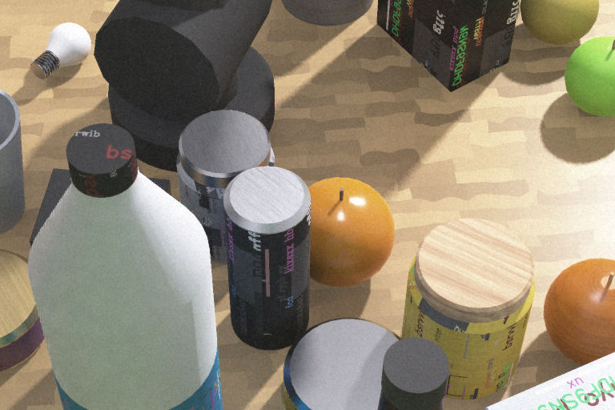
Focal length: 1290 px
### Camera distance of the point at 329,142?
99 centimetres

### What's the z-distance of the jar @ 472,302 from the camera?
77.1 centimetres

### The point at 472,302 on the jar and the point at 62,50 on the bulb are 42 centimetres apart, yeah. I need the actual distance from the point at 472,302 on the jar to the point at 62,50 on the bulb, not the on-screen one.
42 centimetres

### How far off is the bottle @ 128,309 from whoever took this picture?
59.3 centimetres

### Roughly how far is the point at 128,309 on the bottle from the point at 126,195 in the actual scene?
5.6 centimetres

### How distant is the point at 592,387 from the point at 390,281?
19.1 centimetres

